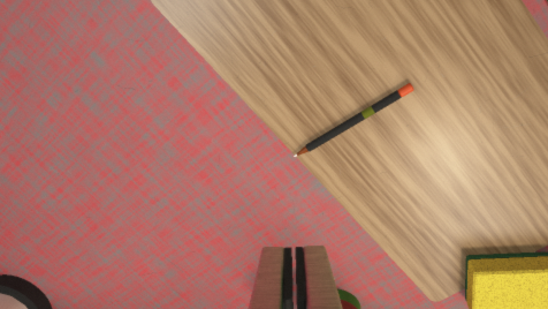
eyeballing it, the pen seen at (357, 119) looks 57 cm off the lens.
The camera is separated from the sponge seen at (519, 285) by 37 cm.
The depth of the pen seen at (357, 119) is 35.1 cm.
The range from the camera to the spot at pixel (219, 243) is 43.9 cm.
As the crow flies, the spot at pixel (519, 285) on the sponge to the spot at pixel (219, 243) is 29.4 cm.
